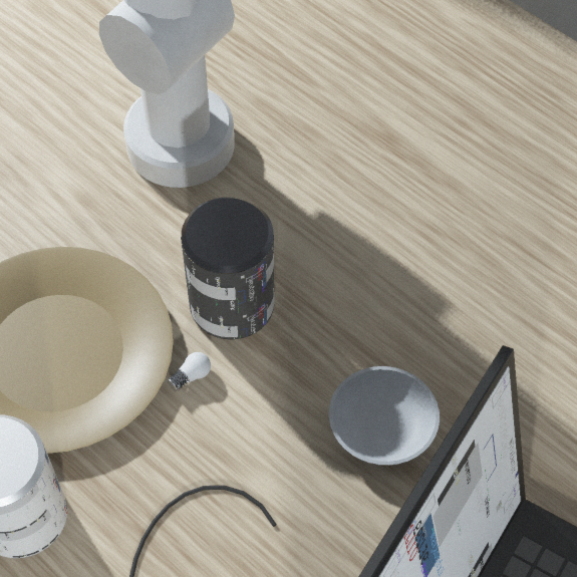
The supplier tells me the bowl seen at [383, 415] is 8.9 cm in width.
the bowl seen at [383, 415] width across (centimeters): 8.9
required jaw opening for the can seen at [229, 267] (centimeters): 7.1
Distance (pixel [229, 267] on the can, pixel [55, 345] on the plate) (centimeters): 18.6
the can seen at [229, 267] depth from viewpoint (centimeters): 93.5
